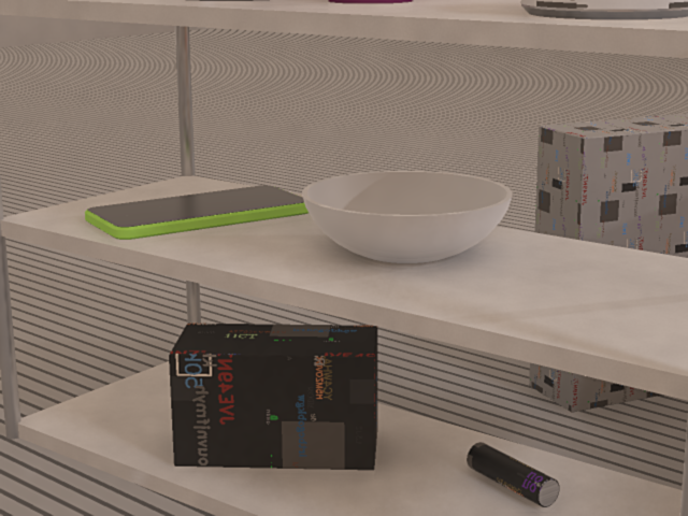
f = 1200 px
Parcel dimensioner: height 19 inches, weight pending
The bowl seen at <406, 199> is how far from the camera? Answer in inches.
30
